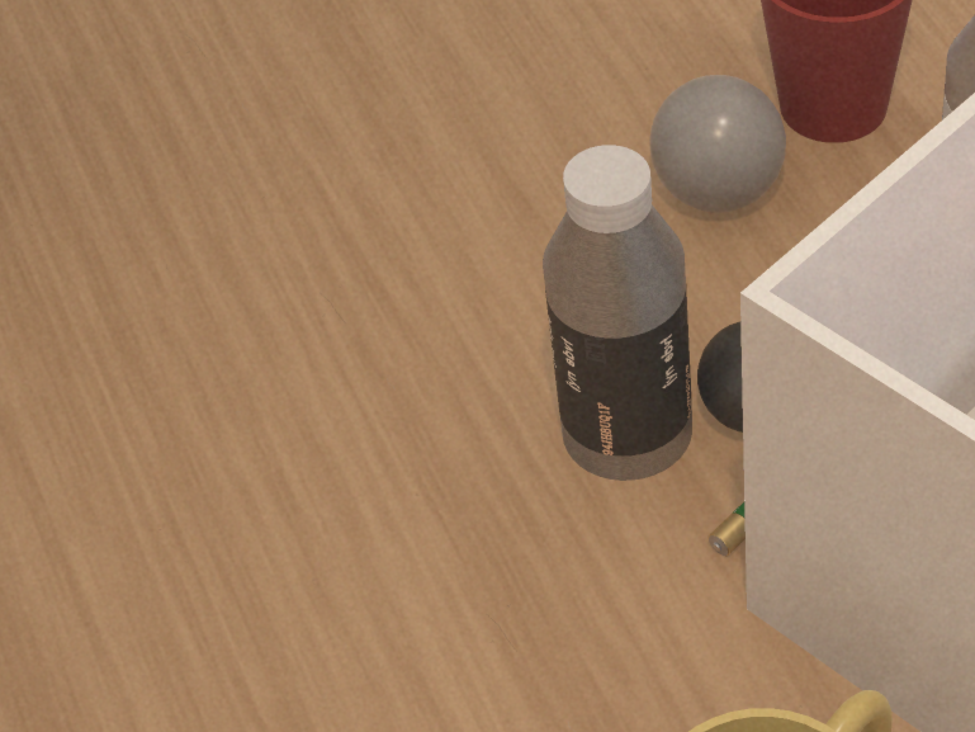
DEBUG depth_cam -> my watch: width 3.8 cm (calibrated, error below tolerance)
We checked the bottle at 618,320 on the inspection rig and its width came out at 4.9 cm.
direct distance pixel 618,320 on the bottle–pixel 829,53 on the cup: 19.6 cm
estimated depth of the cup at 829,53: 94.7 cm
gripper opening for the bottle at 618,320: 4.9 cm
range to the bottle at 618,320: 80.9 cm
